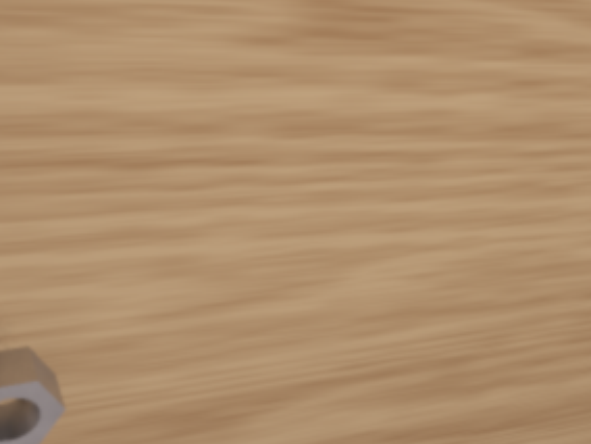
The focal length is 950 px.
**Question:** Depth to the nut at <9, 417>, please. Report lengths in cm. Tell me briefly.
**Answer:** 33.2 cm from the camera.

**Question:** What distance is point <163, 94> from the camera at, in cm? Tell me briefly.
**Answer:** Point <163, 94> sits about 28.6 cm away.

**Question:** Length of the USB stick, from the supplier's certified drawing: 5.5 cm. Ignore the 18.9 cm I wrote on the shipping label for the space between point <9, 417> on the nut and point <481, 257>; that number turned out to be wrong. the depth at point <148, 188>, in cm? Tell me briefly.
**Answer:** Its depth is about 30.5 cm.

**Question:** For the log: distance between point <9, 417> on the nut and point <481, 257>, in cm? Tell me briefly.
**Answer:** Just about 19.3 cm.

